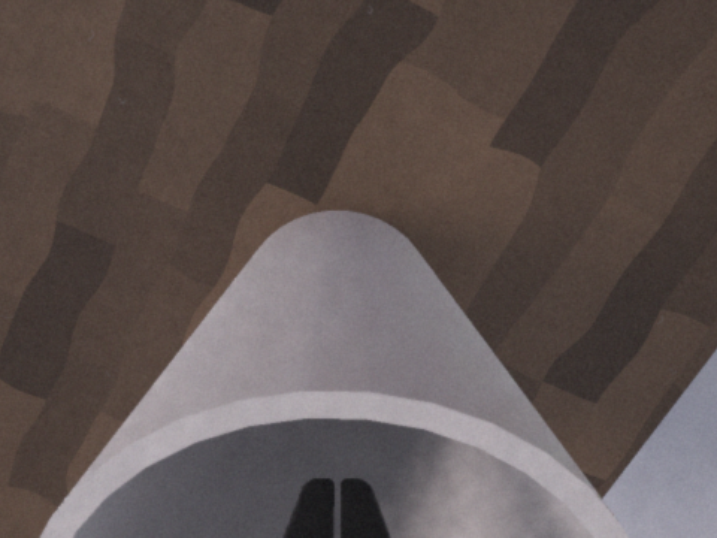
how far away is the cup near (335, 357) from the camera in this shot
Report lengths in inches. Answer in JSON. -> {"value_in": 3}
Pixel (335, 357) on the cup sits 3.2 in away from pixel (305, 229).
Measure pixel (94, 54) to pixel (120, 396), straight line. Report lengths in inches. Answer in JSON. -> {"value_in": 3.6}
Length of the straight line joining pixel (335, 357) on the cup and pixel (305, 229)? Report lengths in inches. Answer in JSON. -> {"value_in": 3.2}
